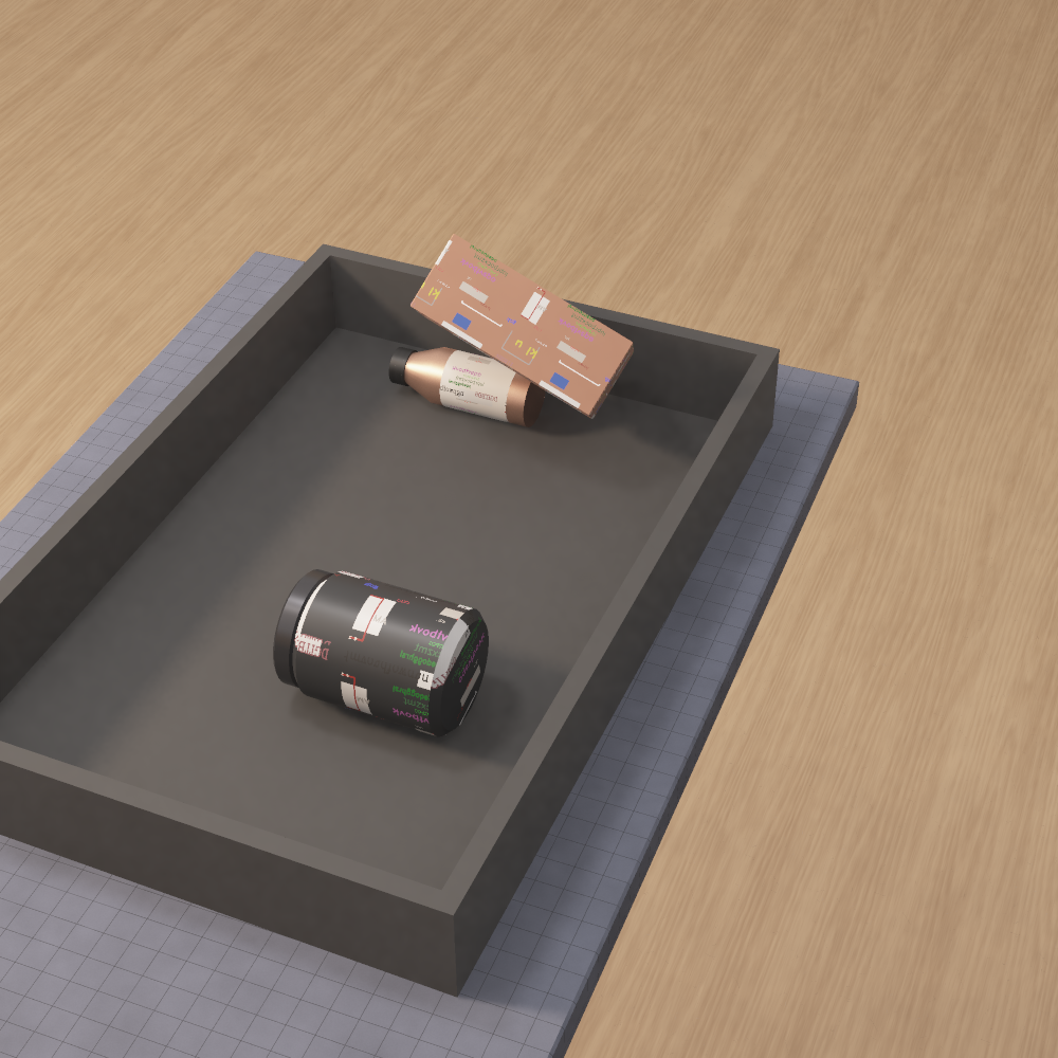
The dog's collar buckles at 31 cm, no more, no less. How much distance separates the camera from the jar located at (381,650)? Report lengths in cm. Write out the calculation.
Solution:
Actual size ~ 8.5 cm
Edge pixels: (362, 712), (398, 587)
Size in the image = sqrt((398 - 362)**2 + (712 - 587)**2) = 130 px
Focal length ~ 1940 px
Distance = focal length * actual size / size in the image = 1940 * 8.5 / 130 = 126.8 cm
